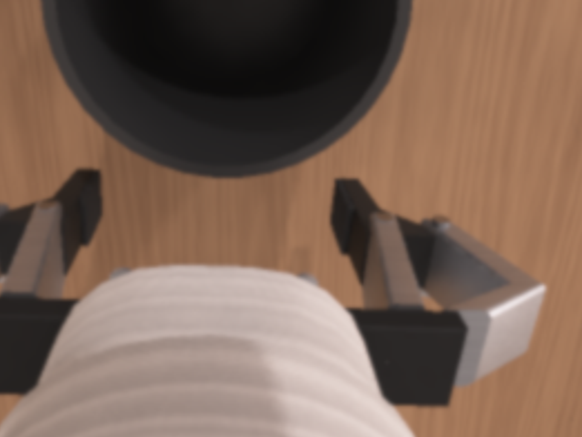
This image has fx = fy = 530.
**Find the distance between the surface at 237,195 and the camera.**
approx. 8.6 inches

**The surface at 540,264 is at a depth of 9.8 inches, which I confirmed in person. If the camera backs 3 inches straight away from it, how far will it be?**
12.8 inches

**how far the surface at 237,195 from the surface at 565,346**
approx. 6.7 inches

